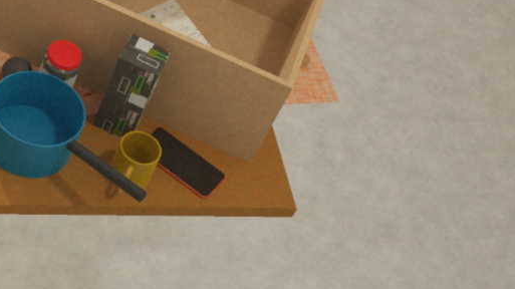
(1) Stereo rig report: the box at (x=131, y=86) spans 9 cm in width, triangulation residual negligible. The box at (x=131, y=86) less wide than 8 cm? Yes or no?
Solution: No
